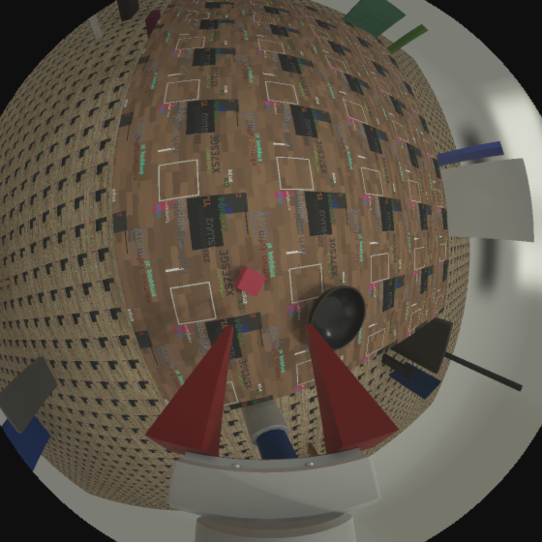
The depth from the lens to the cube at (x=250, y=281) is 9.6 in.
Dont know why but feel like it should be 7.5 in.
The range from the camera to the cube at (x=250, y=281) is 9.6 in.
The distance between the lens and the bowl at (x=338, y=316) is 12.8 in.
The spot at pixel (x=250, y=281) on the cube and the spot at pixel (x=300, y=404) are 66.6 in apart.
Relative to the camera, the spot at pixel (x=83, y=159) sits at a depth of 27.2 in.
